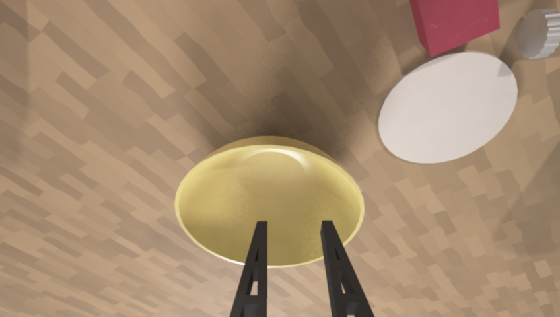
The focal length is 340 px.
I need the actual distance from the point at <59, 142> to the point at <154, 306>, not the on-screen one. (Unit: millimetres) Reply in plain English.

Going straight from the point at <59, 142> to the point at <154, 306> covers 300 millimeters.

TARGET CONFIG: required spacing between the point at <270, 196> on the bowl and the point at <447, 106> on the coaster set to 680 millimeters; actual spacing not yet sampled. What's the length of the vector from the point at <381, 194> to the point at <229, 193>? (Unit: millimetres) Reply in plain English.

From the point at <381, 194> to the point at <229, 193> it is 144 millimeters.

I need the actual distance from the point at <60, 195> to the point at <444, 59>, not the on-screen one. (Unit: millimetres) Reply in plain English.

The straight-line distance between the point at <60, 195> and the point at <444, 59> is 356 millimeters.

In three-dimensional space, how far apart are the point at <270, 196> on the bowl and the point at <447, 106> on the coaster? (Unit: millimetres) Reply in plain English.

The distance from the point at <270, 196> on the bowl to the point at <447, 106> on the coaster is 168 millimeters.

